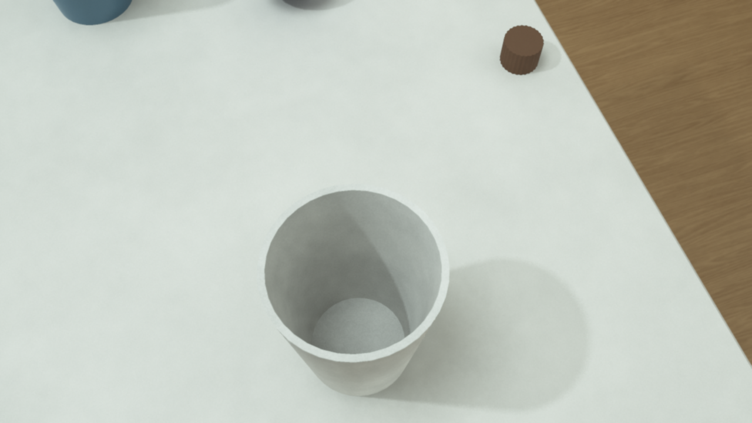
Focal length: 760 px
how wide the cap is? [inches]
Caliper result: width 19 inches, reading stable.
That 19 inches doesn't fit this picture. I'd estimate 0.9 inches.

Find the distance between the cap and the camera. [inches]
17.6 inches

